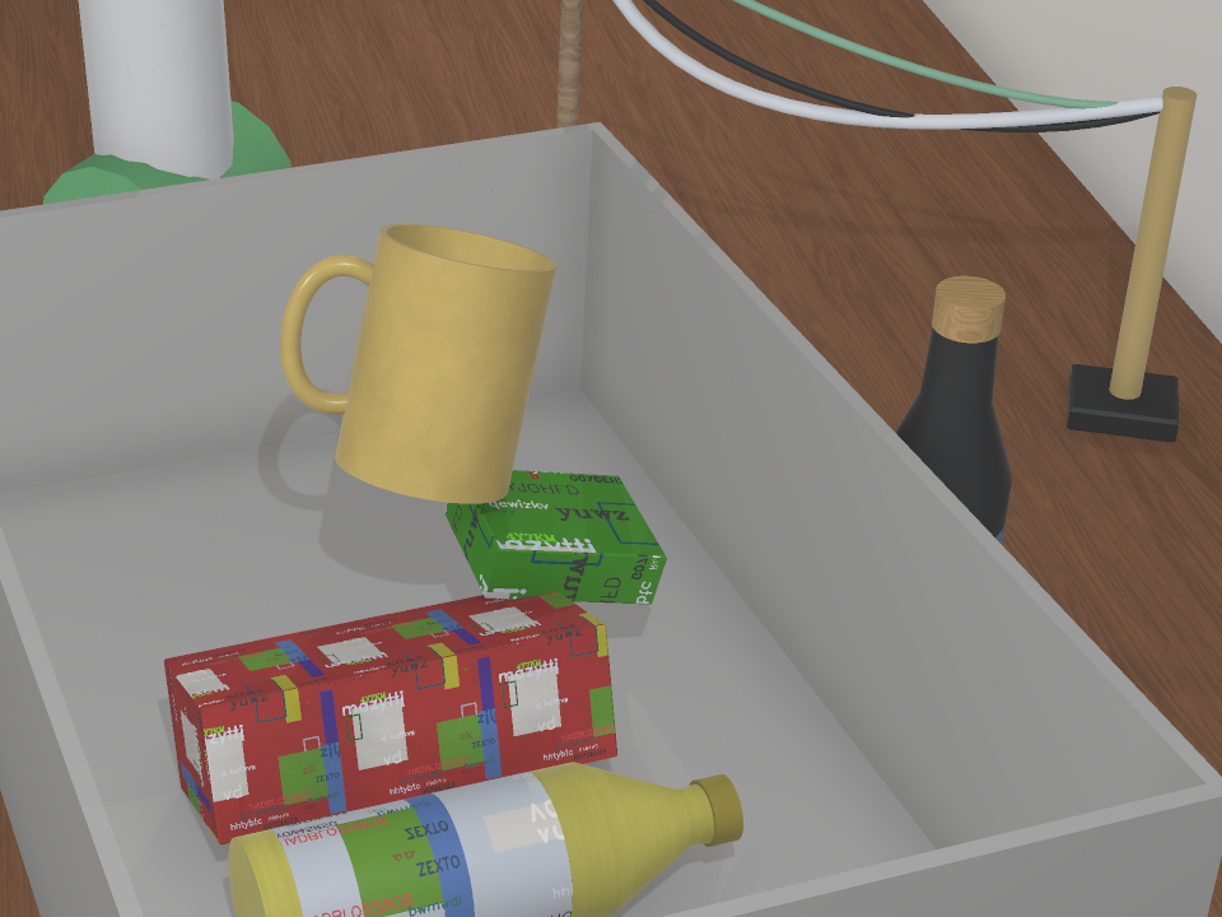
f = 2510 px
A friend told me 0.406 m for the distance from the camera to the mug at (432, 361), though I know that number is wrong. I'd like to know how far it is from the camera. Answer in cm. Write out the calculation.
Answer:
Actual size ≈ 11.9 cm
Edges: (281, 329), (530, 383)
Size in the image = √((530 - 281)² + (383 - 329)²) = 255 px
Distance = focal length · actual size / size in the image = 2510 · 11.9 / 255 = 117.1 cm
